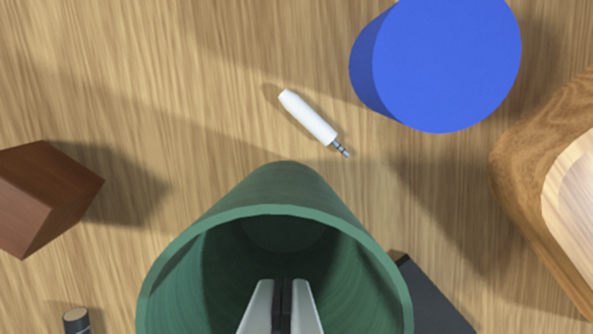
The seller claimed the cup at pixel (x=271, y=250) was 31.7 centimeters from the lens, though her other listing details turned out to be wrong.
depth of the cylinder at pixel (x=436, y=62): 13.5 centimeters.
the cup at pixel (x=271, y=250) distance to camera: 21.7 centimeters.
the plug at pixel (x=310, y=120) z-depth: 19.1 centimeters.
